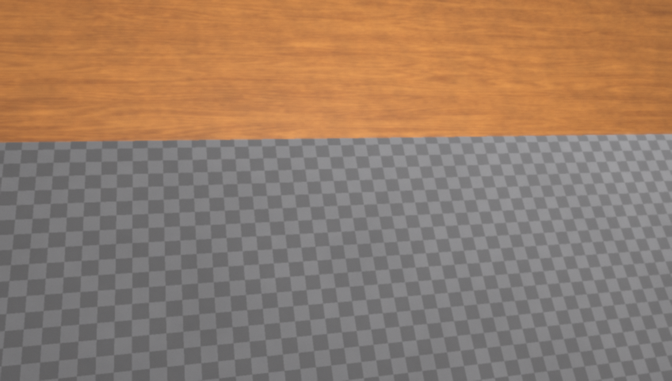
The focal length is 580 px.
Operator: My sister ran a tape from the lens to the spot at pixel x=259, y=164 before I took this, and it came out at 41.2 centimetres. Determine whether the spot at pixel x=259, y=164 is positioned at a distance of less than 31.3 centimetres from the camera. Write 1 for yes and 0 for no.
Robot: 0
